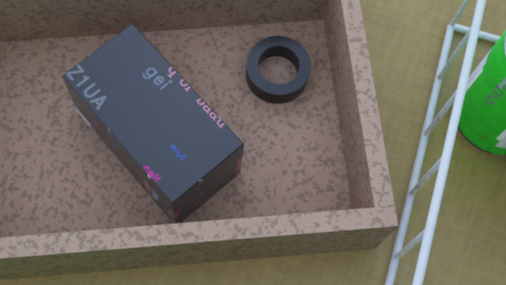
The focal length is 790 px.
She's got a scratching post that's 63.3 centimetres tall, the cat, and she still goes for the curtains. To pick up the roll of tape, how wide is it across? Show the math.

Distance from the camera ≈ 60.1 cm
Edges: (247, 61), (308, 78)
Span in the image = √((308 - 247)² + (78 - 61)²) = 63 px
True span = distance from the camera × span in the image / focal length = 60.1 × 63 / 790 = 4.8 cm
